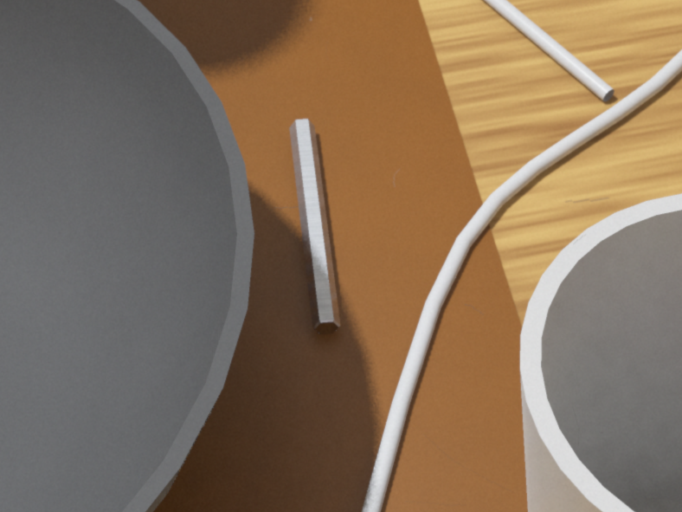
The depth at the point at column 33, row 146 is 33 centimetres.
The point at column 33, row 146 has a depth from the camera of 33 centimetres.
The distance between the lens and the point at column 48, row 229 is 32 centimetres.
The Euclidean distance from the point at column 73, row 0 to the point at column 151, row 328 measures 7 centimetres.
